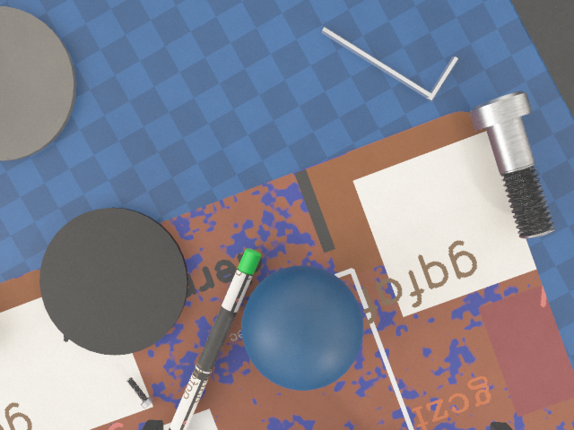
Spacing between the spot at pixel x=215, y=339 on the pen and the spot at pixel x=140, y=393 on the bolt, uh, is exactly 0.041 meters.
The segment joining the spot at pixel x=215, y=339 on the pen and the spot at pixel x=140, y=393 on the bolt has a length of 0.041 meters.
